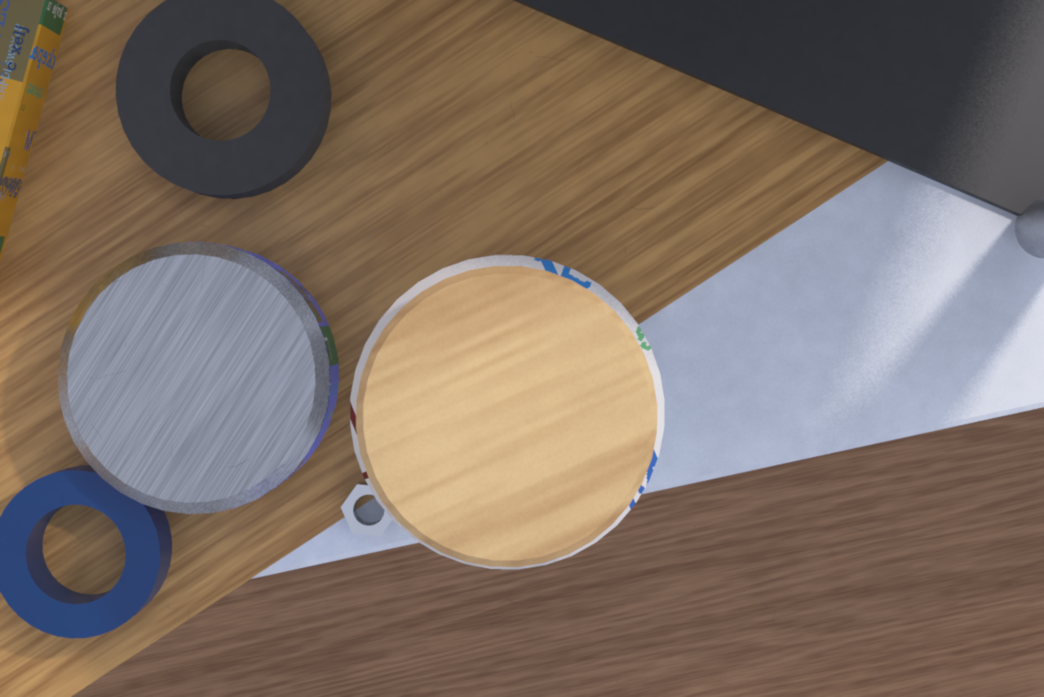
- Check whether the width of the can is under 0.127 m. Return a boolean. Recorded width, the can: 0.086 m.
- True
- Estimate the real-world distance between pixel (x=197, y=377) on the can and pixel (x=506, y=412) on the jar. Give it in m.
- Taking depth into account, pixel (x=197, y=377) on the can and pixel (x=506, y=412) on the jar are 0.137 m apart.
